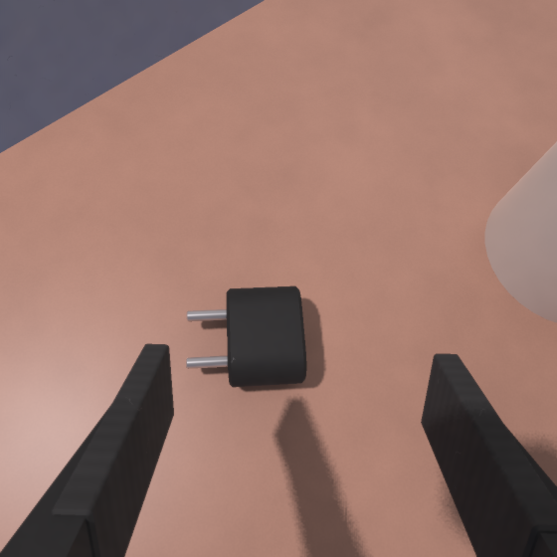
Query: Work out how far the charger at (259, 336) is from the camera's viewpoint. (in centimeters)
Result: Estimated at 16.5 centimeters.
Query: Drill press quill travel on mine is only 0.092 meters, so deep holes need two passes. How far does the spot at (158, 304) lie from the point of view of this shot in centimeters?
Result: 19.2 centimeters or so.
